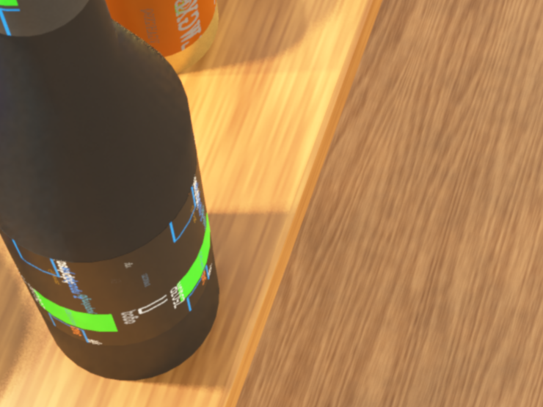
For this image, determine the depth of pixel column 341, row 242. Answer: Approx. 1366 mm
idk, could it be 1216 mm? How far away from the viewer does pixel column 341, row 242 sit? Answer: Approx. 1366 mm
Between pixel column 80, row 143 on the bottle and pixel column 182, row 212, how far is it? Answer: Approx. 58 mm
